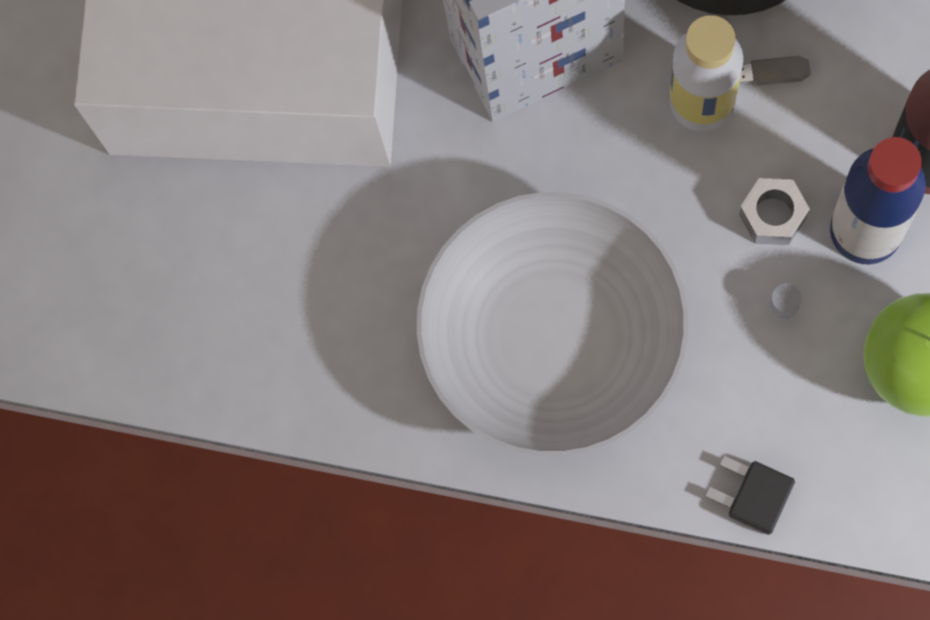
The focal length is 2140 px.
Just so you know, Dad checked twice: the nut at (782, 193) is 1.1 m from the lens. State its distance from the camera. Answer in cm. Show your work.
Distance = 110.0 cm, as given
There's nothing to calculate: the depth is 110.0 cm.
